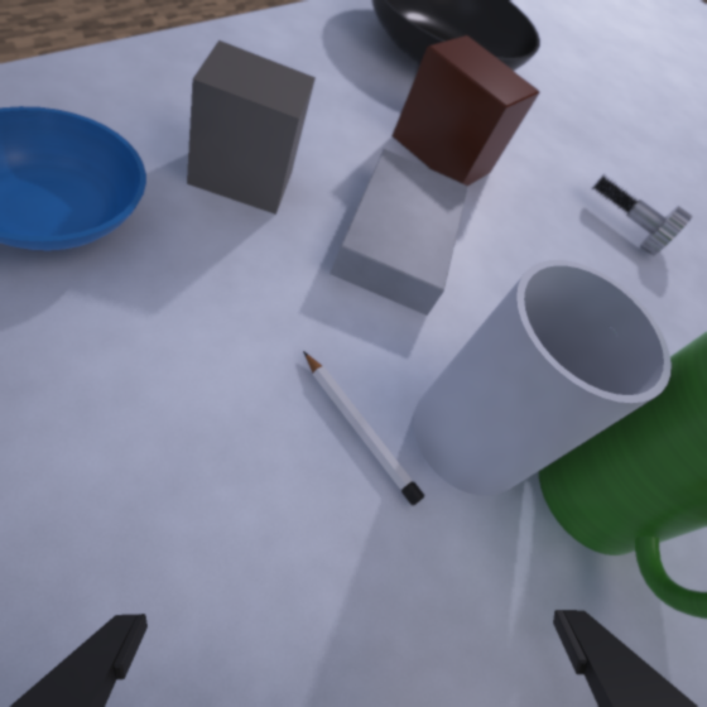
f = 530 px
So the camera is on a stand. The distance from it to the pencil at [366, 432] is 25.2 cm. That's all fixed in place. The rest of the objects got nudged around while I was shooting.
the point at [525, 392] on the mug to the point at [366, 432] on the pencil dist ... 8.4 cm
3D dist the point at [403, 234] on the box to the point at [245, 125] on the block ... 10.5 cm
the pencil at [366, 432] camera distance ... 25.2 cm
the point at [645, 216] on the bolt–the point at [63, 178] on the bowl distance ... 40.4 cm
